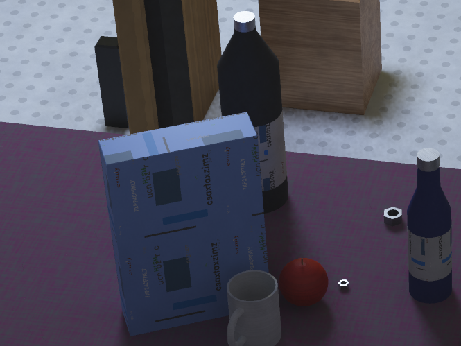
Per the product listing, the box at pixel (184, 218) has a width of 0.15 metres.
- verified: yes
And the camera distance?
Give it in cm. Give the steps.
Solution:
Actual size ≈ 15.0 cm, as given
Edges: (112, 235), (263, 213)
Size in the image = √((263 − 112)² + (235 − 213)²) = 153 px
Focal length ≈ 1990 px
Distance from the camera = focal length × actual size / size in the image = 1990 × 15.0 / 153 = 195.1 cm
